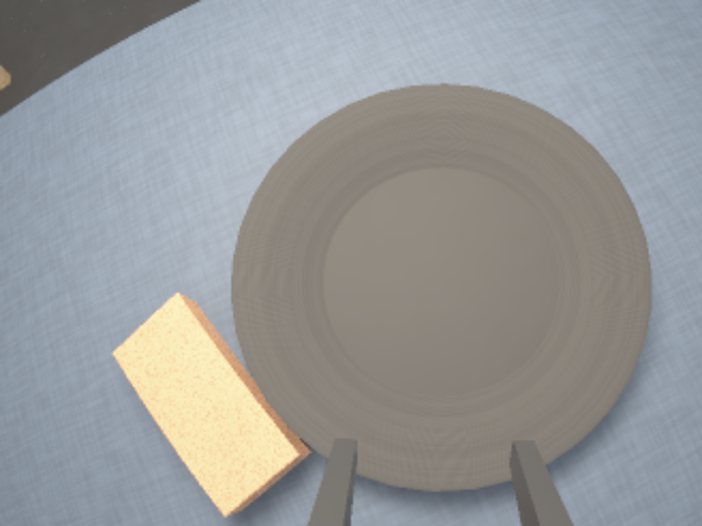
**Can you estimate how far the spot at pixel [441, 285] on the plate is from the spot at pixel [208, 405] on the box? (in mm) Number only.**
160

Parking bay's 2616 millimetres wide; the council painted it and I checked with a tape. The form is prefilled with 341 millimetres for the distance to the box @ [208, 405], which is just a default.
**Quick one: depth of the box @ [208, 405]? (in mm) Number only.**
311

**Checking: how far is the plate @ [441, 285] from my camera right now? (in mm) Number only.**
337

